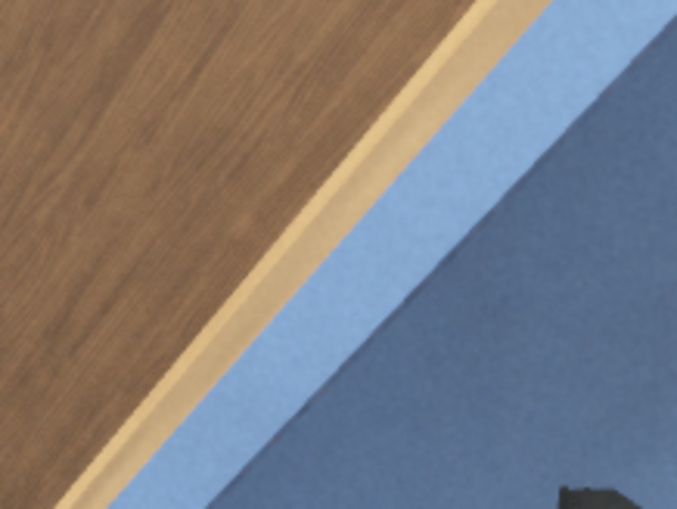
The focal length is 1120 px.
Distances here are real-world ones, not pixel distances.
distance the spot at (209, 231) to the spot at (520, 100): 82.1 centimeters
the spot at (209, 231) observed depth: 89.4 centimeters
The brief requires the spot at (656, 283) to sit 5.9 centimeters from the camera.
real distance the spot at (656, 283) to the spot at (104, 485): 7.9 centimeters
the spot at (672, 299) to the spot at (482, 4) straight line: 3.6 centimeters
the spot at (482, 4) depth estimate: 11.8 centimeters
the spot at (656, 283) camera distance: 11.3 centimeters
